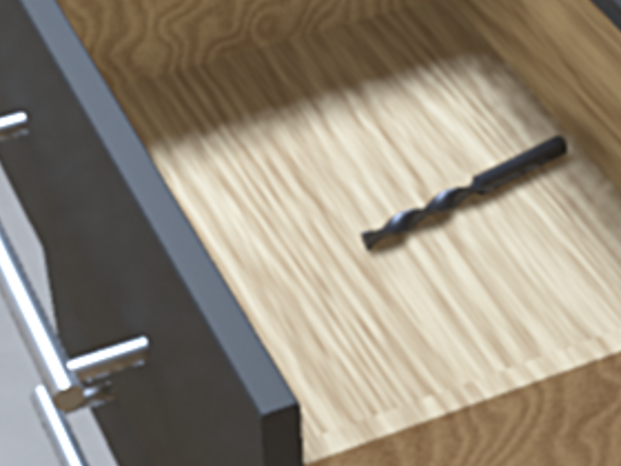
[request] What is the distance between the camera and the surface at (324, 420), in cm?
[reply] Approximately 67.7 cm.
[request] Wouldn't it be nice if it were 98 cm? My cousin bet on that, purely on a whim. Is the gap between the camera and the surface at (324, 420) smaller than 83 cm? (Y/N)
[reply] Y.
